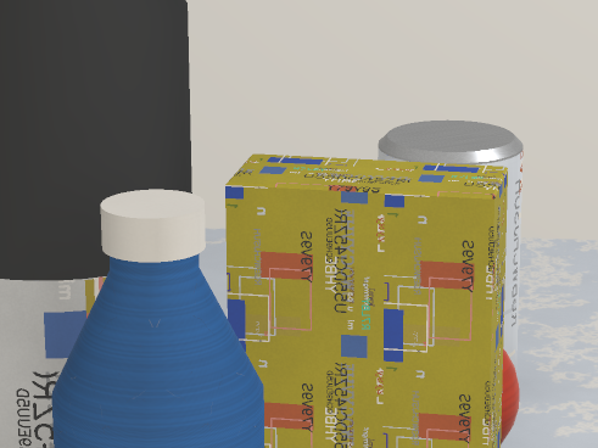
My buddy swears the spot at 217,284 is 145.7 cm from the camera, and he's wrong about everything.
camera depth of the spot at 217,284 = 114.7 cm
